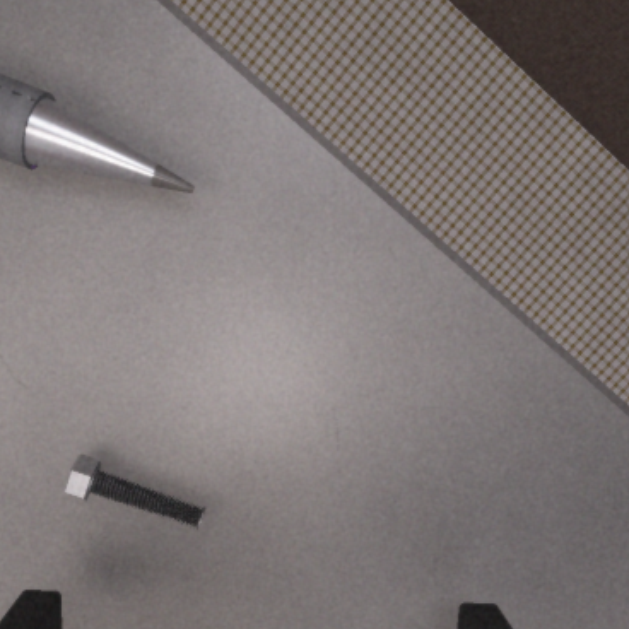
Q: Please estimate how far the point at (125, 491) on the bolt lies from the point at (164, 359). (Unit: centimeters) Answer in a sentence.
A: Taking depth into account, the point at (125, 491) on the bolt and the point at (164, 359) are 2.6 cm apart.
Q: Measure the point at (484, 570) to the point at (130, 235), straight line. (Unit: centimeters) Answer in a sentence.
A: In the real scene, the point at (484, 570) and the point at (130, 235) are separated by 9.7 cm, point to point.
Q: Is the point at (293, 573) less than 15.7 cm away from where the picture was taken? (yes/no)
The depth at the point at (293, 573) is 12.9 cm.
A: Yes.
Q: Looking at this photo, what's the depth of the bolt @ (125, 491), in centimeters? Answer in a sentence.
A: The distance between the lens and the bolt @ (125, 491) is 12 cm.
